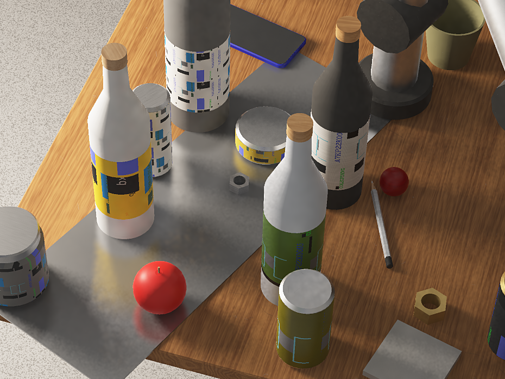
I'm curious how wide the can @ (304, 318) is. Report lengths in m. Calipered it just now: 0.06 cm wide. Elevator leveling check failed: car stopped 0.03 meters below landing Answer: That 0.06 cm doesn't fit this picture. I'd estimate 0.06 meters.
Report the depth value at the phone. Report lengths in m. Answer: approx. 2.2 meters
